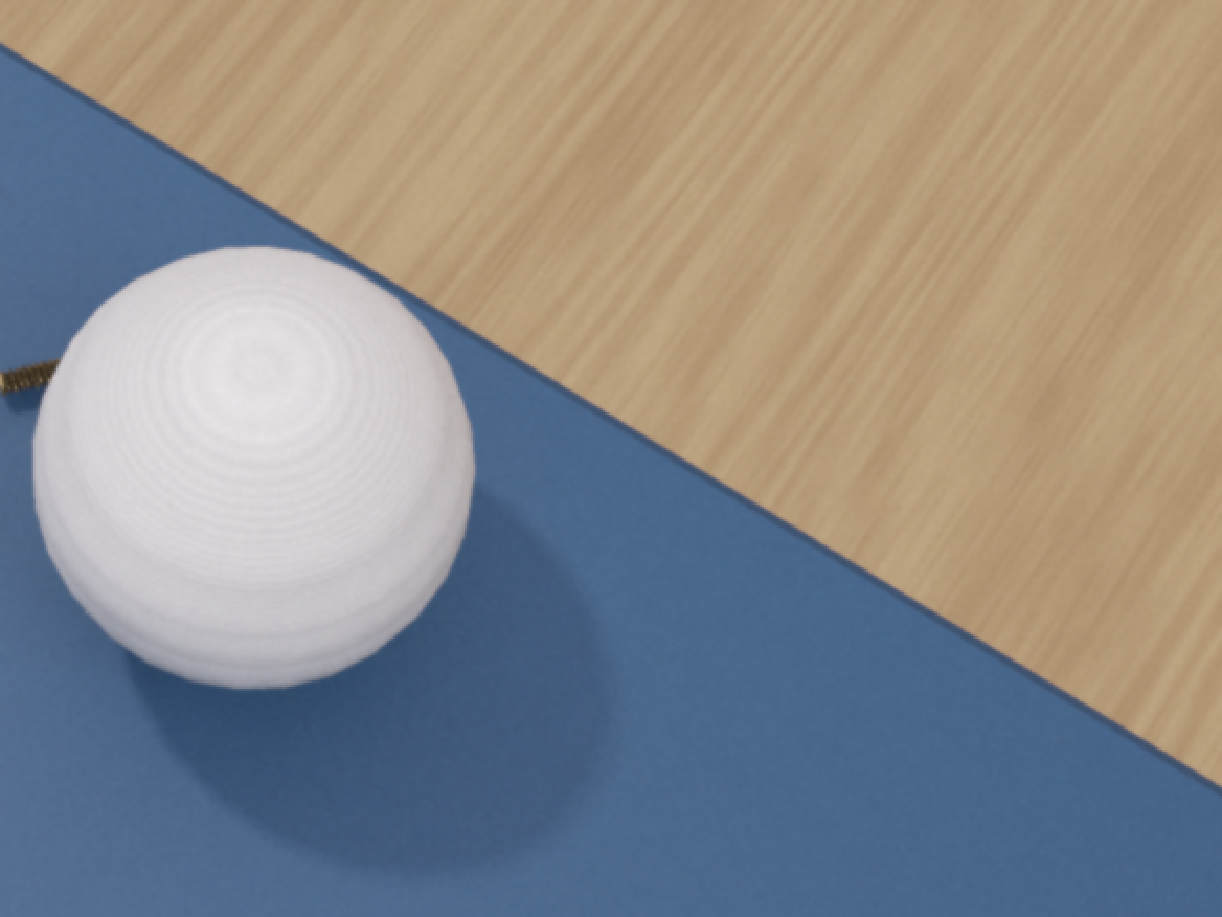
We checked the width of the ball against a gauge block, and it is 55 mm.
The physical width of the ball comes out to 55 mm.
